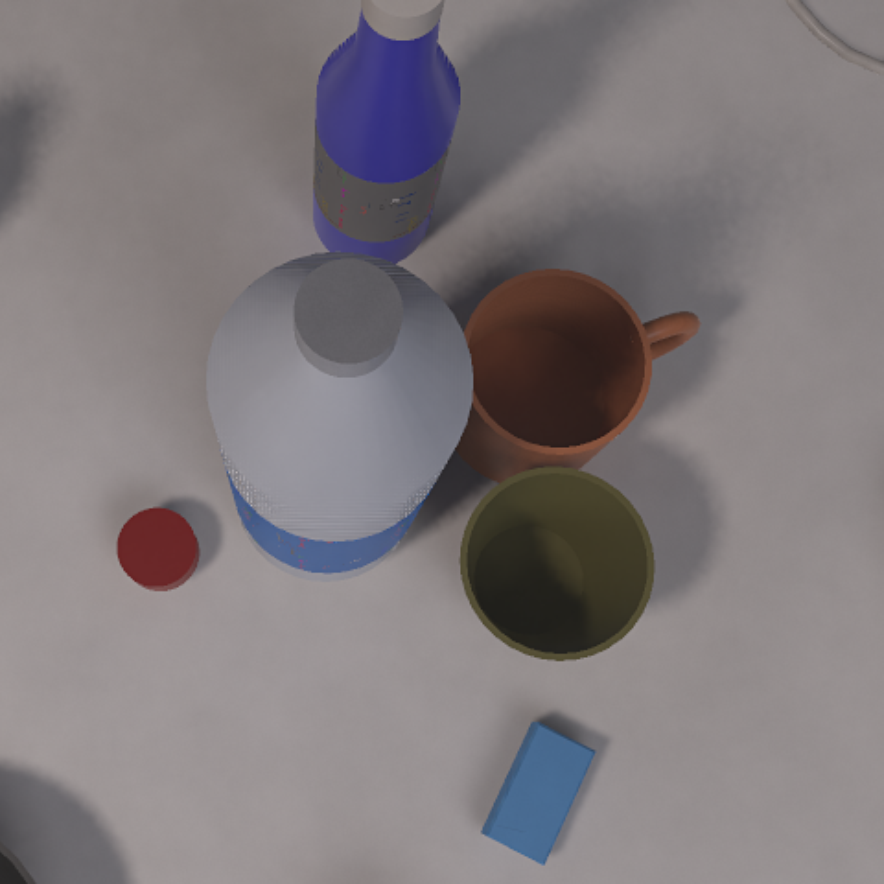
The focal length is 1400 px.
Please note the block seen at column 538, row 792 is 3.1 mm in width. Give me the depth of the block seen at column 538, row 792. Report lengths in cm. I'd say 64.2 cm.
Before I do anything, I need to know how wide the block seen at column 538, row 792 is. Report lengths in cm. That 3.1 mm doesn't fit this picture. I'd estimate 3.1 cm.
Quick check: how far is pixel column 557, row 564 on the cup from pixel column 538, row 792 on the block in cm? Straight line: 10.9 cm.
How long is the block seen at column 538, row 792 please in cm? Probably 5.7 cm.
